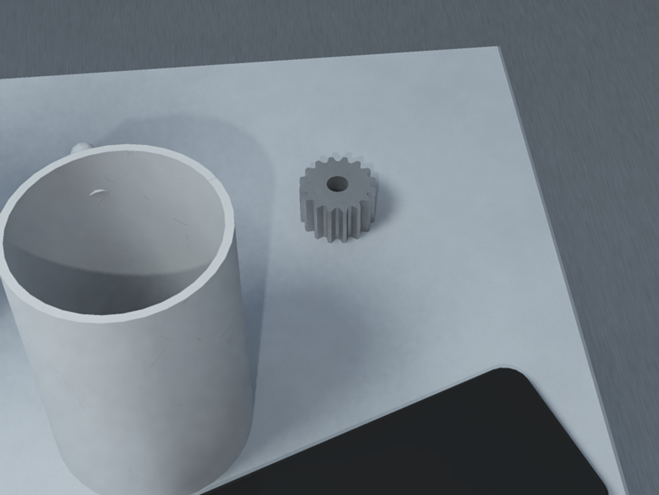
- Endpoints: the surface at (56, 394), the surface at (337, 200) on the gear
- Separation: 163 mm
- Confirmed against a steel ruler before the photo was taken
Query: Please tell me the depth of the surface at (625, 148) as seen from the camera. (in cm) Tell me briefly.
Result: The surface at (625, 148) sits 158.6 centimeters from the camera.
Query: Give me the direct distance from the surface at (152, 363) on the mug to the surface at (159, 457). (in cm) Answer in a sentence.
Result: The segment joining the surface at (152, 363) on the mug and the surface at (159, 457) has a length of 5.5 centimeters.
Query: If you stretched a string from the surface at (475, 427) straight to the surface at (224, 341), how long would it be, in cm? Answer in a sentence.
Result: The 3D distance between the surface at (475, 427) and the surface at (224, 341) comes to 11.1 centimeters.
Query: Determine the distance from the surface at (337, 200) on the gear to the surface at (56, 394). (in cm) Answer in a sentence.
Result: The distance from the surface at (337, 200) on the gear to the surface at (56, 394) is 16.3 centimeters.
